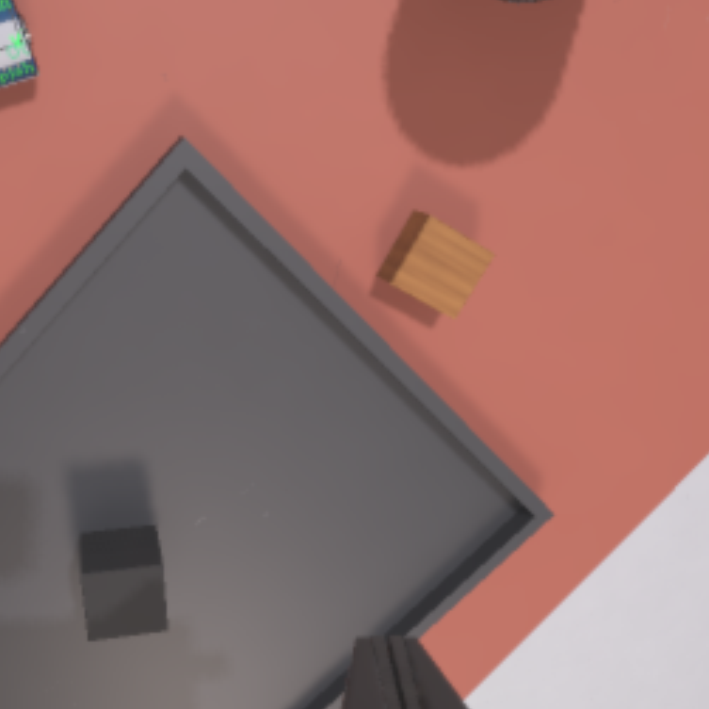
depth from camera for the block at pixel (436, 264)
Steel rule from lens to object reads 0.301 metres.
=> 0.301 metres
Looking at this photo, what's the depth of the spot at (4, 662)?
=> 0.304 metres
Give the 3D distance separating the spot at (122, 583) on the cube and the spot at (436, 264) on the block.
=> 0.171 metres
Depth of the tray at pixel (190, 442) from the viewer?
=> 0.303 metres
